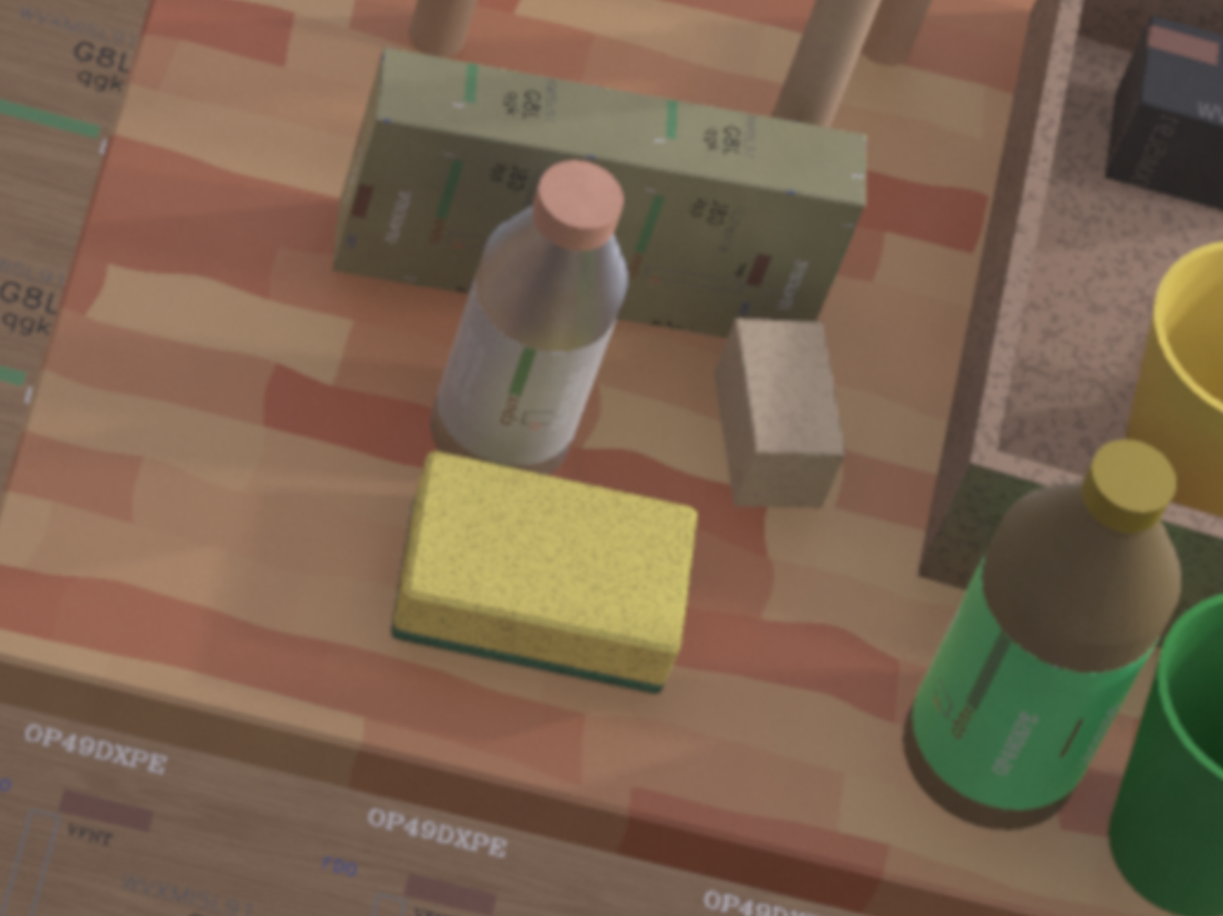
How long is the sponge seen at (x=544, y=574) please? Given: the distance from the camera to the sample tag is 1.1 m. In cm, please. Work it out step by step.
Distance from the camera ≈ 176.6 cm
Edges: (406, 544), (683, 602)
Apparent size = √((683 - 406)² + (602 - 544)²) = 283 px
Focal length ≈ 4920 px
True size = distance from the camera · apparent size / focal length = 176.6 · 283 / 4920 = 10.2 cm
